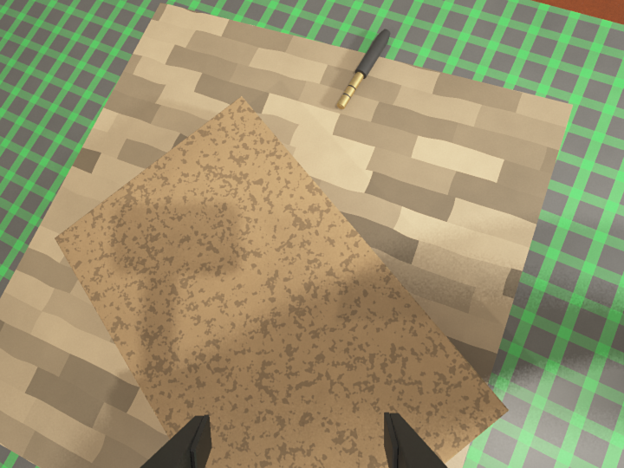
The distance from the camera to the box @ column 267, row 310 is 24.5 cm.
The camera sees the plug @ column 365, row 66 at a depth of 30.7 cm.
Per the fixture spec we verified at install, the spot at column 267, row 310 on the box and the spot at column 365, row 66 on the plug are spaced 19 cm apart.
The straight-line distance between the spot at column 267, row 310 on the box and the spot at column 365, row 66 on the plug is 19 cm.
